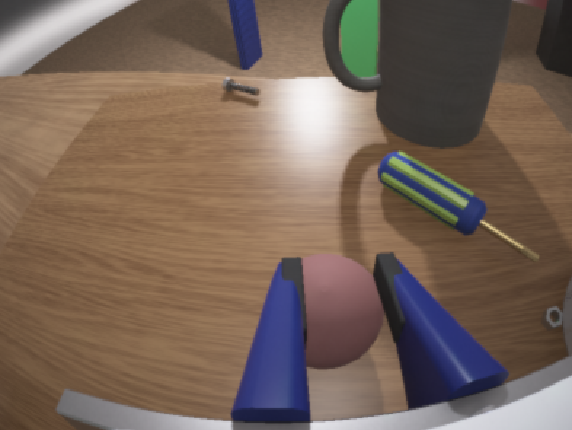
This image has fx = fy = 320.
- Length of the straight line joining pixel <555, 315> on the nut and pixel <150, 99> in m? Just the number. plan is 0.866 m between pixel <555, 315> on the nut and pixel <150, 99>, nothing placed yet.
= 0.335
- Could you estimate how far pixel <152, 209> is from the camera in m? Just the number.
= 0.182
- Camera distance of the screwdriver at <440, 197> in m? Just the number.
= 0.142
